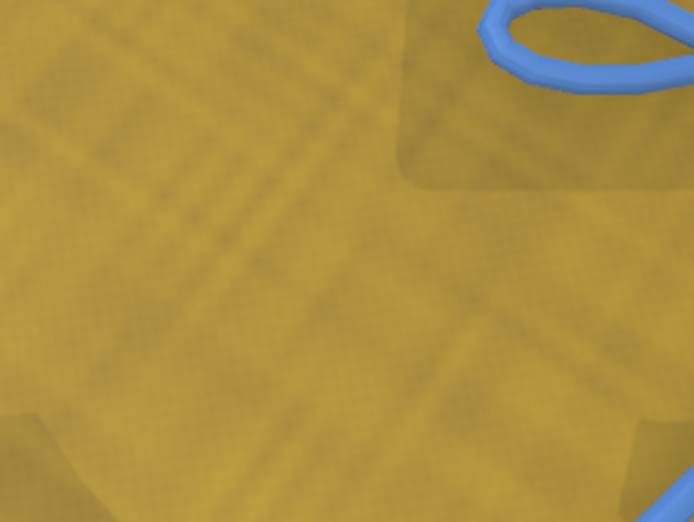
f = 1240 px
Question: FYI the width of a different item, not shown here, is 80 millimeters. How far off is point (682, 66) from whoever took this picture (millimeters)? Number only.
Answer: 153

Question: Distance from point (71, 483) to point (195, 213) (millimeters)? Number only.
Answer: 33

